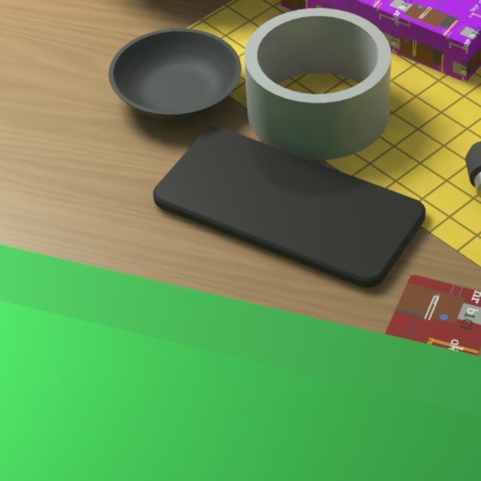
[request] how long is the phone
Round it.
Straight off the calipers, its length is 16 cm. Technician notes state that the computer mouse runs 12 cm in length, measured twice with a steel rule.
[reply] 16 cm
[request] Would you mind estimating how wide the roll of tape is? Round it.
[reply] 9 cm
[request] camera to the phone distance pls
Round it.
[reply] 101 cm
